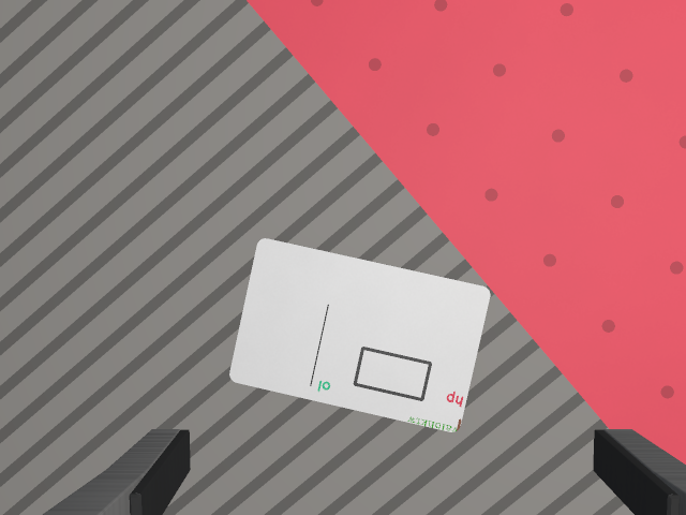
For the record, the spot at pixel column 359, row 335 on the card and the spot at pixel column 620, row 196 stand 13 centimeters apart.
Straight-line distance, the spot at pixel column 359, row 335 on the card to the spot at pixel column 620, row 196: 13 centimeters.
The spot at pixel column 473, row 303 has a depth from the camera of 24.3 centimeters.
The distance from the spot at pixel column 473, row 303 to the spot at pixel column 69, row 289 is 18.4 centimeters.
